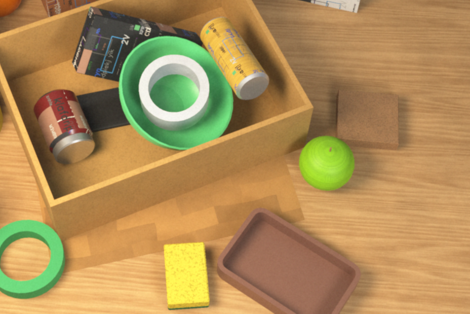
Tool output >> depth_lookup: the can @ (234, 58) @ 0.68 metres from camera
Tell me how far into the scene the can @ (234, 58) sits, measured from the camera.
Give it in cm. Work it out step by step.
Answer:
Depth = 68.0 cm (given)
No estimate is needed, so the answer is 68.0 cm.
